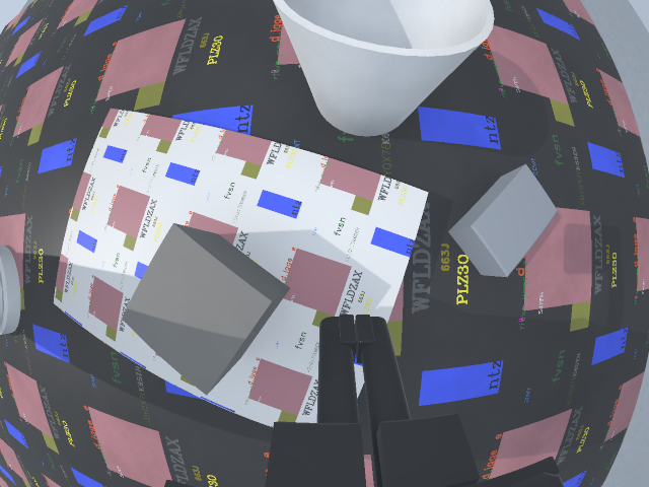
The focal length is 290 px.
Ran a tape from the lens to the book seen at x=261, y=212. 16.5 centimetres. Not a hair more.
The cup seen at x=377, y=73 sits 10.1 centimetres from the camera.
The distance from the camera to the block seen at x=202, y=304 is 10.8 centimetres.
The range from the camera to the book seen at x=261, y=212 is 16.5 centimetres.
